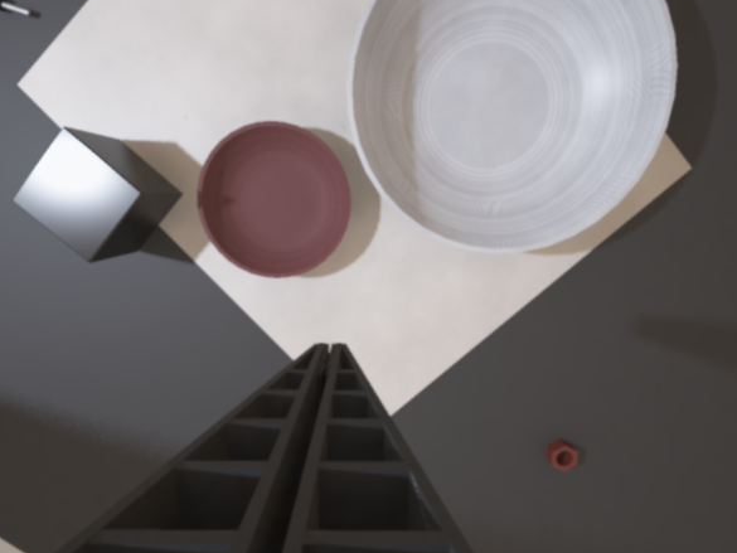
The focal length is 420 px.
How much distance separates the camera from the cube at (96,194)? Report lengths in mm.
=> Approx. 238 millimetres.
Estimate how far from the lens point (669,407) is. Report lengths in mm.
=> Approx. 322 millimetres.
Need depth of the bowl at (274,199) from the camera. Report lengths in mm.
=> Approx. 288 millimetres.
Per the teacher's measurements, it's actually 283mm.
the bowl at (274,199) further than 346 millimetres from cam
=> No.
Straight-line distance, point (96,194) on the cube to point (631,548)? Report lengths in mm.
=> Approx. 466 millimetres.
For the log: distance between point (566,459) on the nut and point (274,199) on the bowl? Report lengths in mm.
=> Approx. 291 millimetres.
